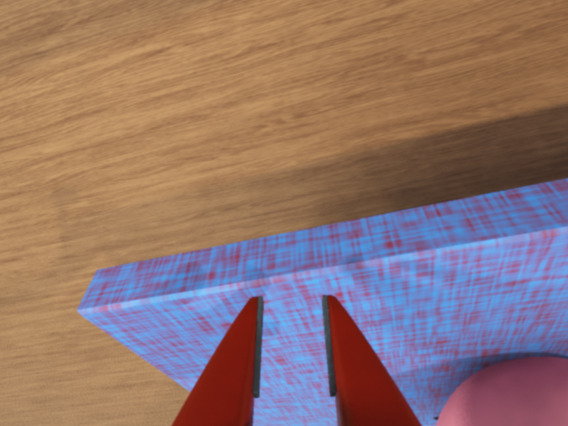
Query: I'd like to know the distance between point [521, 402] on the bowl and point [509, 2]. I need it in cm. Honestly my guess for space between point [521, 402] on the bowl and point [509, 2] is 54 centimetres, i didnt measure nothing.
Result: 75.4
